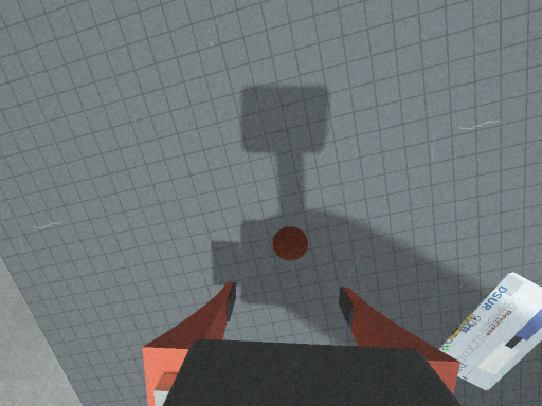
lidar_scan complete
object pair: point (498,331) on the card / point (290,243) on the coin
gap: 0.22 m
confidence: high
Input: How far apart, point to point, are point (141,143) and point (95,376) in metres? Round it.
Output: 0.28 m
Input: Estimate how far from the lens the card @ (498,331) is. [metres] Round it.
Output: 0.2 m
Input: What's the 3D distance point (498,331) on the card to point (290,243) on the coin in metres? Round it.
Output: 0.22 m
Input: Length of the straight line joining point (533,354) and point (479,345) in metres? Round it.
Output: 0.06 m
